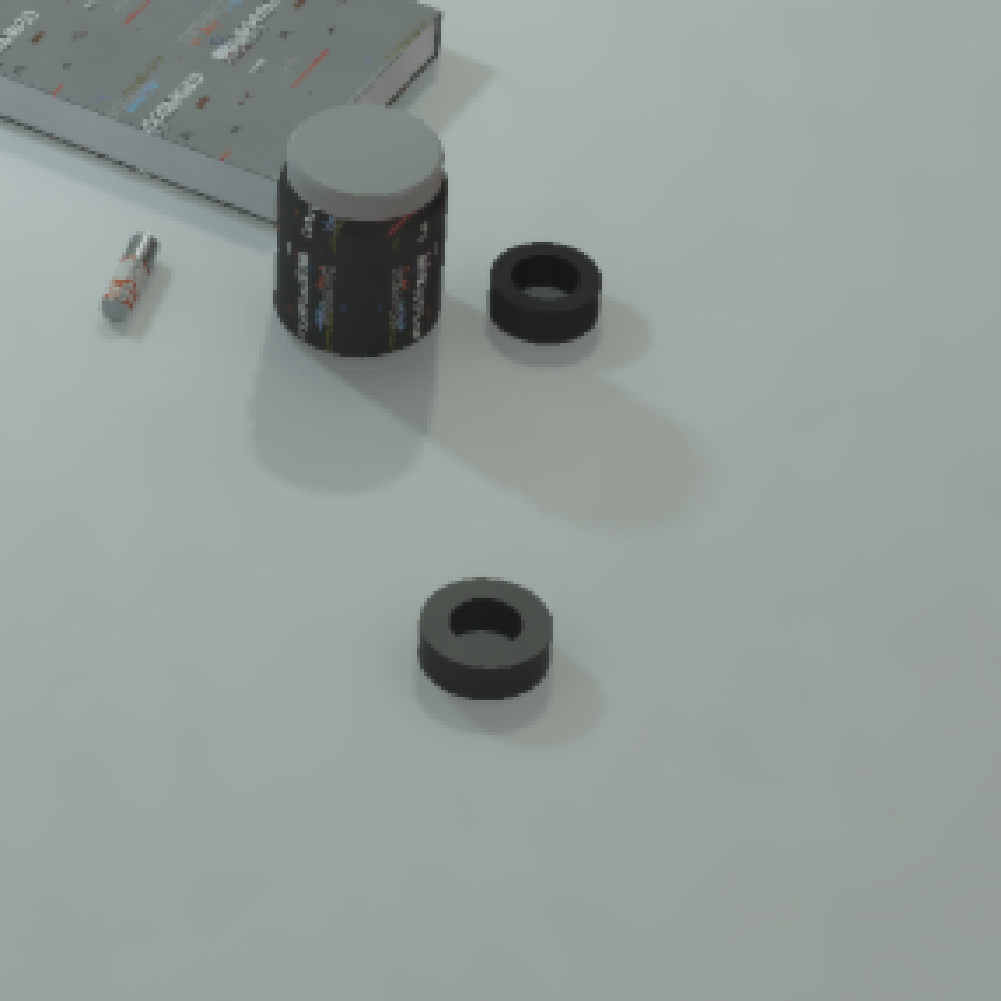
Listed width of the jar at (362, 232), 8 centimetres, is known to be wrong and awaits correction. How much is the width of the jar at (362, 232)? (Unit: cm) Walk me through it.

Distance from the camera ≈ 328.2 cm
Edges: (276, 226), (441, 234)
Size in the image = √((441 - 276)² + (234 - 226)²) = 165 px
Focal length ≈ 7310 px
Actual size = distance from the camera × size in the image / focal length = 328.2 × 165 / 7310 = 7.4 cm
